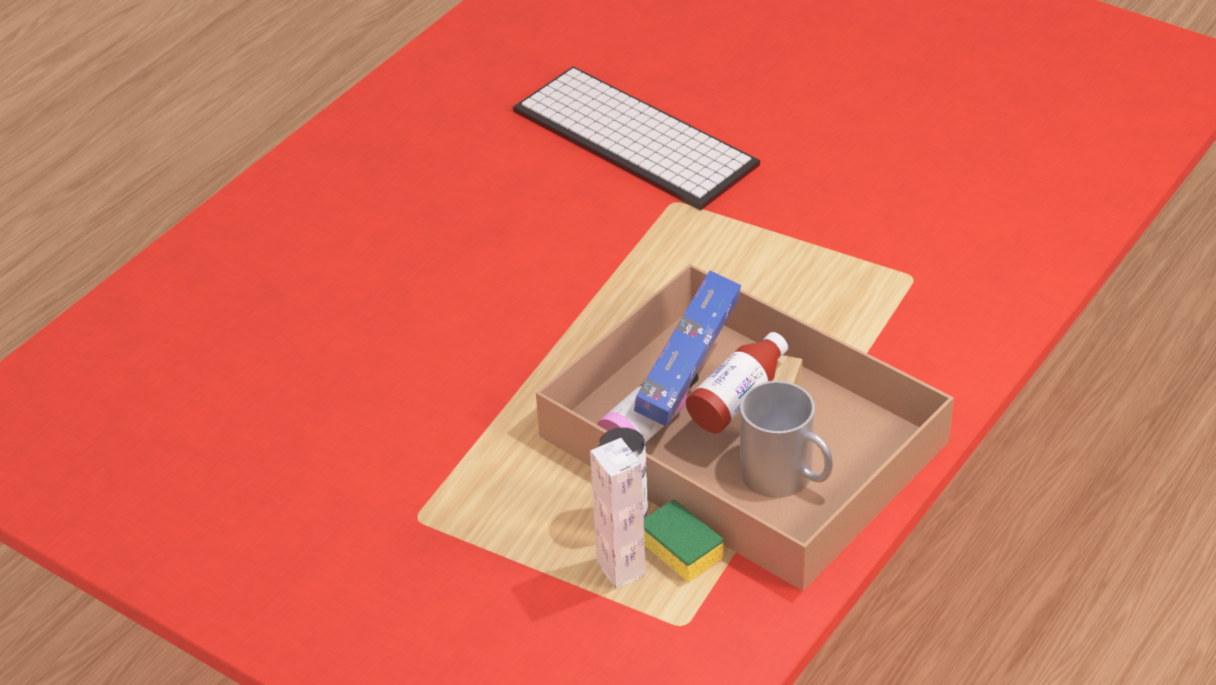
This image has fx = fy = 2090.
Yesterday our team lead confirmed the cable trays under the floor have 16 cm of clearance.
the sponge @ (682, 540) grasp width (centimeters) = 6
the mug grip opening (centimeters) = 10
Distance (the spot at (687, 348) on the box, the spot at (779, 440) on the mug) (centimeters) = 18
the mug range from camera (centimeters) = 241
